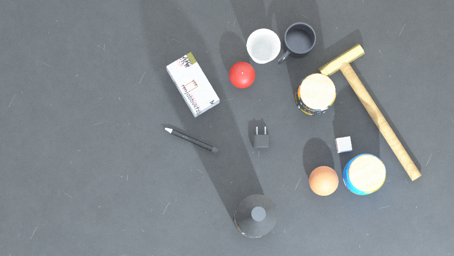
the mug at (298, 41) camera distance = 3.42 meters
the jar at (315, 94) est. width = 0.08 meters
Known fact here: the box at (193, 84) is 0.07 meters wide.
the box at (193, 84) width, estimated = 0.07 meters
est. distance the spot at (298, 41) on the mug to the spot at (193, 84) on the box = 0.29 meters
